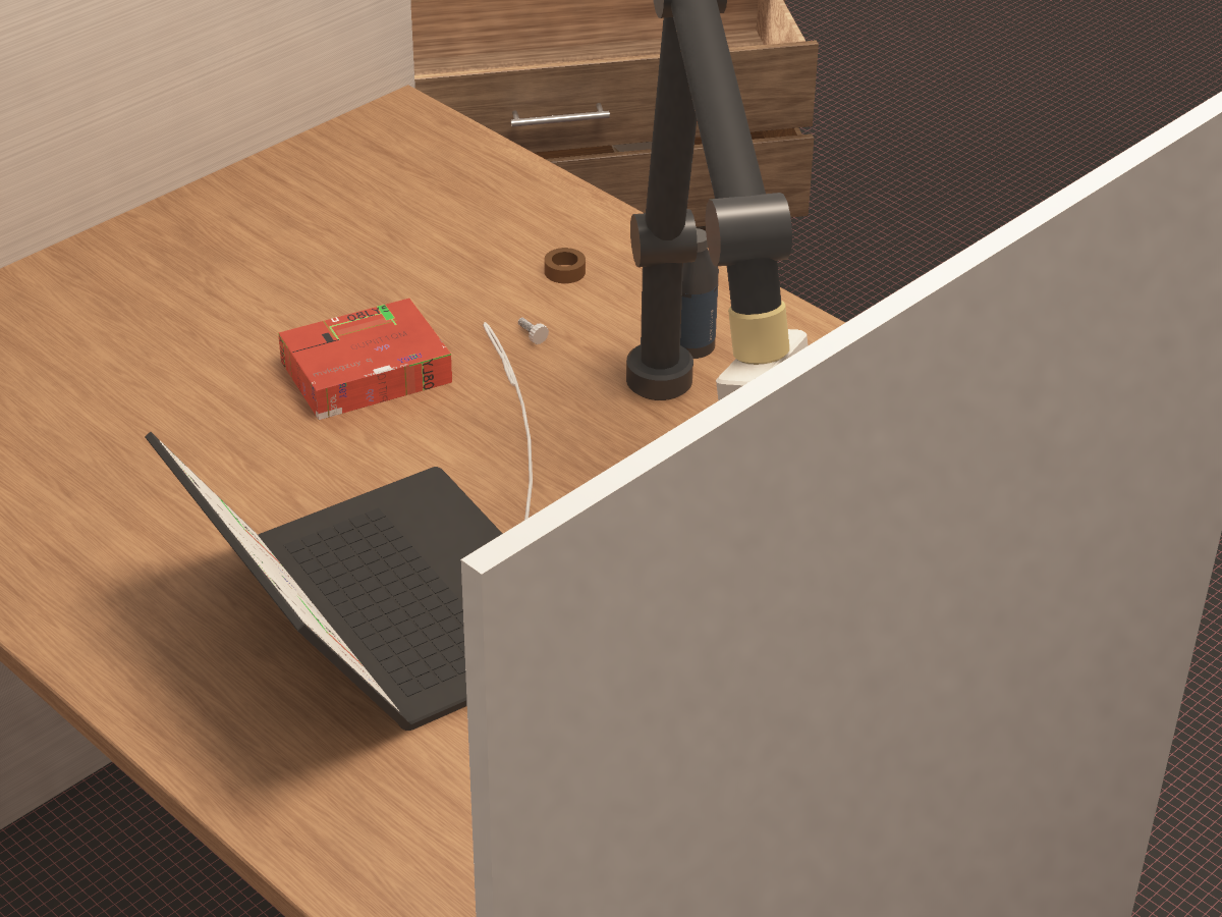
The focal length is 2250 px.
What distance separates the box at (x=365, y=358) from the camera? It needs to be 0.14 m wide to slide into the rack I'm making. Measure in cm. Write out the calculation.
Real span ≈ 17.1 cm
Endpoints: (292, 378), (438, 337)
Apparent span = √((438 − 292)² + (378 − 337)²) = 152 px
Distance = focal length × real span / apparent span = 2250 × 17.1 / 152 = 253.1 cm
